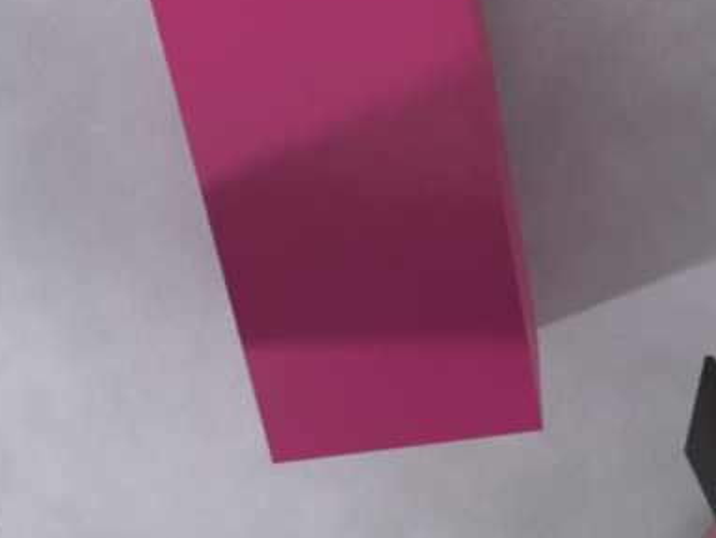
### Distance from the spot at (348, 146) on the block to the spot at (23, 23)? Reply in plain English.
That's roughly 8.8 cm.

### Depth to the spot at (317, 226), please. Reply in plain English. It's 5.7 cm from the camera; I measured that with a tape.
That's 5.7 cm.

